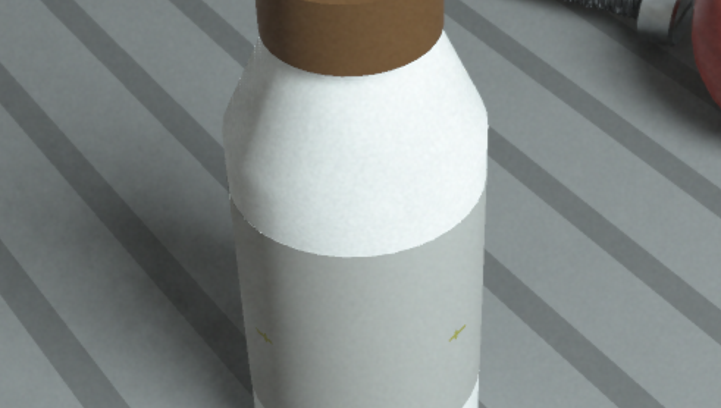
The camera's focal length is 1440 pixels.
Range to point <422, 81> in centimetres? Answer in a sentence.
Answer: In camera coordinates, point <422, 81> has a depth of 23 centimeters.
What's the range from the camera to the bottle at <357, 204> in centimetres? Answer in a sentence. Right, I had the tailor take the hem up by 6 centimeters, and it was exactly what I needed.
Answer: The camera is separated from the bottle at <357, 204> by 23 centimeters.
